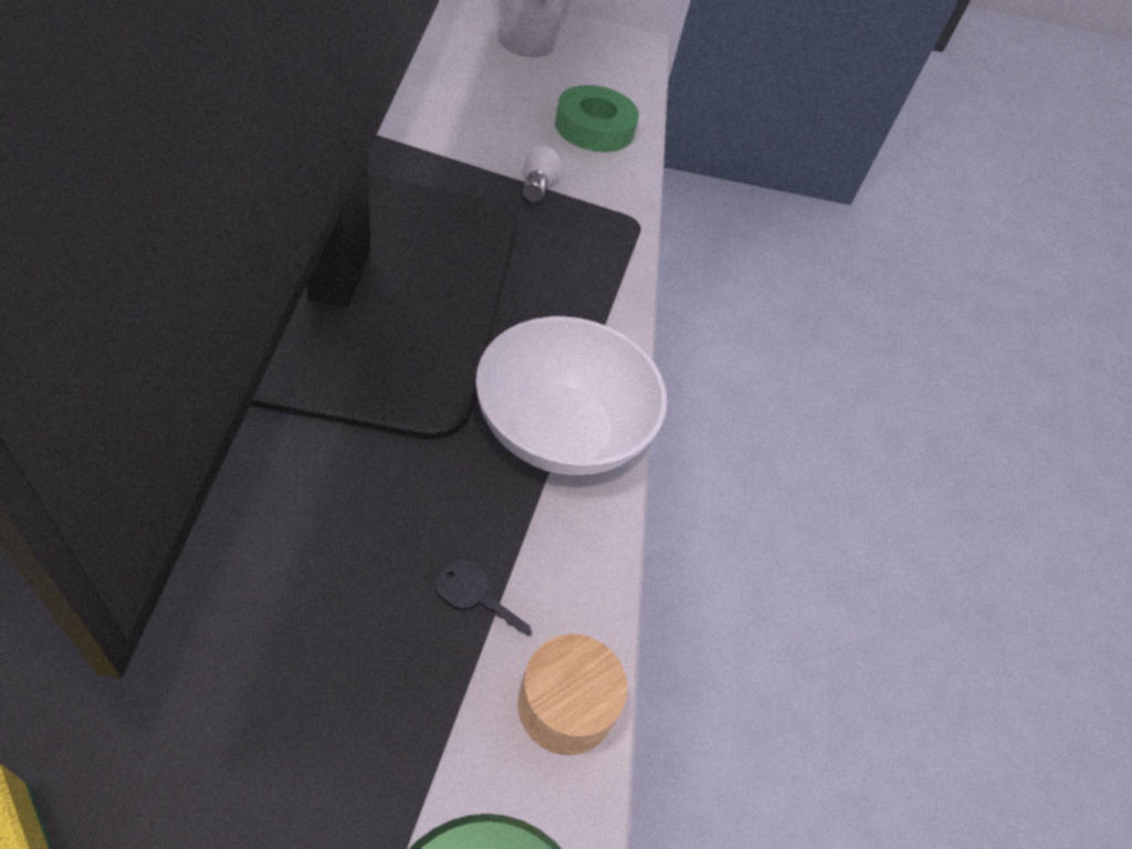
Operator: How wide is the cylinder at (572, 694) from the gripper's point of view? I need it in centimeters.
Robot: 4.6 cm
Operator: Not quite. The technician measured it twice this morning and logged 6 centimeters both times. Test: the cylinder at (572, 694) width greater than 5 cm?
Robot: Yes
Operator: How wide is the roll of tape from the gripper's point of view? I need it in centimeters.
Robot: 8.7 cm
